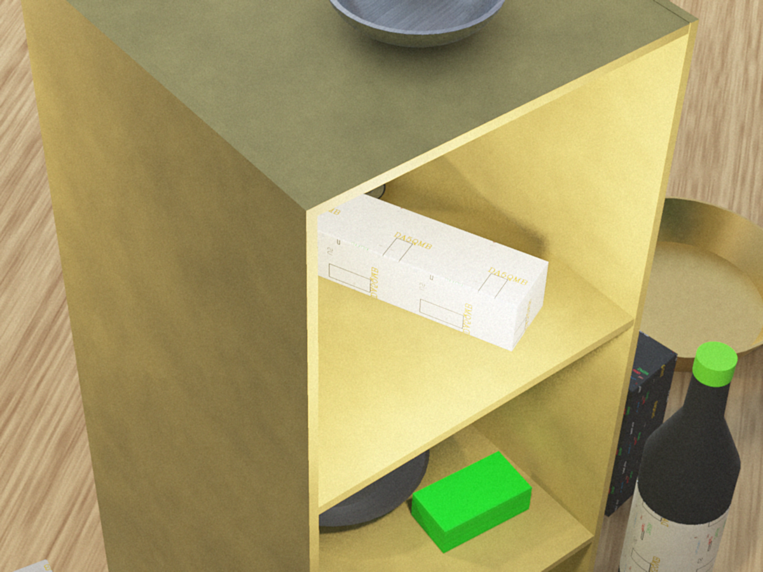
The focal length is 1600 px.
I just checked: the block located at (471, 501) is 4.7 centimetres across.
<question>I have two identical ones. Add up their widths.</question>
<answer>It works out to 9.4 centimetres.</answer>
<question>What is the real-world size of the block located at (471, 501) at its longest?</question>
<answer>8 centimetres end to end.</answer>
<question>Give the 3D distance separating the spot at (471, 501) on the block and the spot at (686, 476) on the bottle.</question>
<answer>I get 19.2 centimetres.</answer>
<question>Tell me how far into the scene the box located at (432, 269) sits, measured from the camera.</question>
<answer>96.8 centimetres.</answer>
